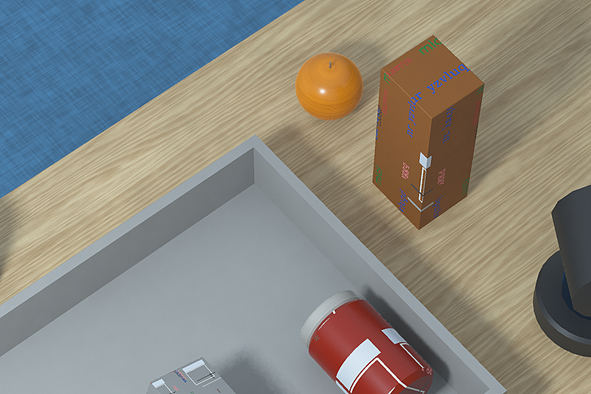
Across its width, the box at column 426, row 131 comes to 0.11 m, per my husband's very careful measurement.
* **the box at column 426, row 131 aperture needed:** 0.11 m.
